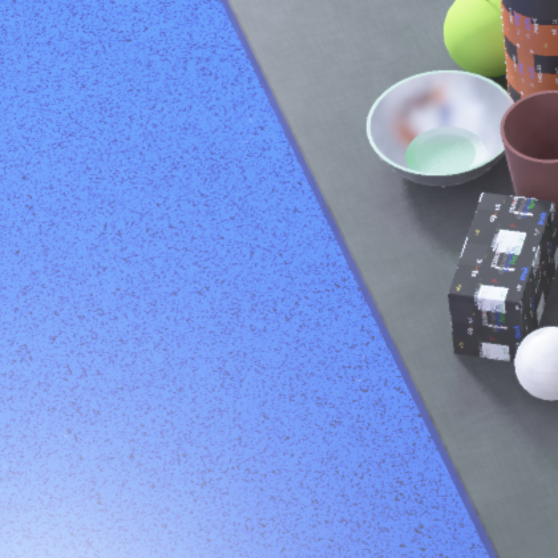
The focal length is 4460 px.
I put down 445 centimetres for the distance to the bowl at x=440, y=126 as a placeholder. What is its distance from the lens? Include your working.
Physical span ≈ 11.6 cm
Edges: (369, 114), (501, 138)
Span in the image = √((501 − 369)² + (138 − 114)²) = 134 px
Depth = focal length × physical span / span in the image = 4460 × 11.6 / 134 = 386.1 cm
